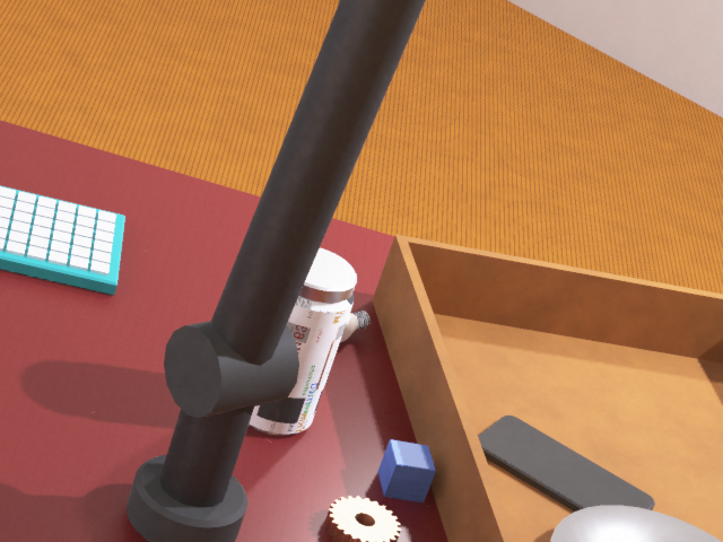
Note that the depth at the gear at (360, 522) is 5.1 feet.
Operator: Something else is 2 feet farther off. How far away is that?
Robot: 7.1 feet
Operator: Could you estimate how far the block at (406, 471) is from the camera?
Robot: About 5.2 feet
